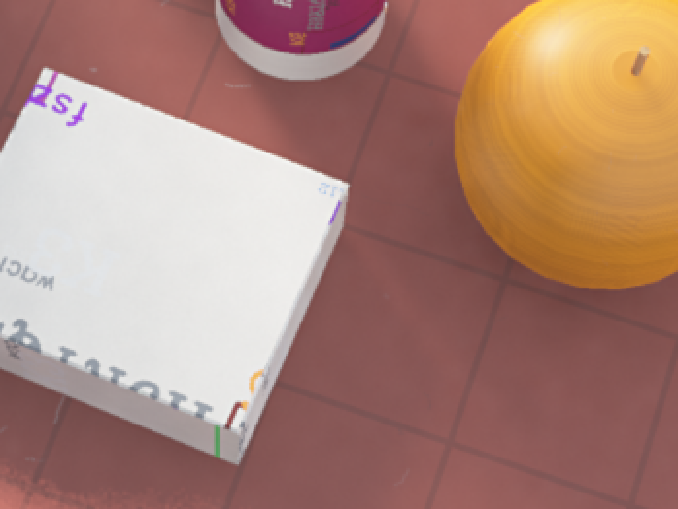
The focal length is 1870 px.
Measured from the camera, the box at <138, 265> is 480 millimeters away.
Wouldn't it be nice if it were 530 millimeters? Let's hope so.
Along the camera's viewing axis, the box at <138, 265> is 480 millimeters out.
